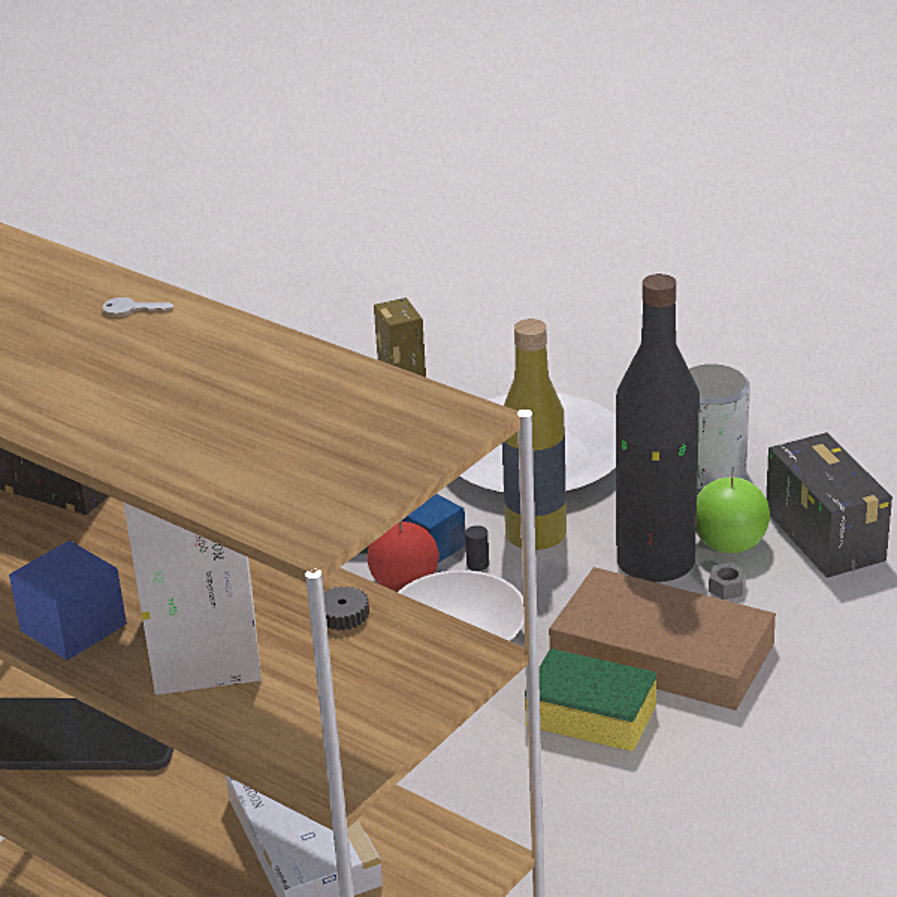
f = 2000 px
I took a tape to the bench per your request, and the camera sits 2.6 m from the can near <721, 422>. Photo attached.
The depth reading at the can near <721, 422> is 2.6 m.
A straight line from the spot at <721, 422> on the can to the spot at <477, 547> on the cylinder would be 0.36 m long.
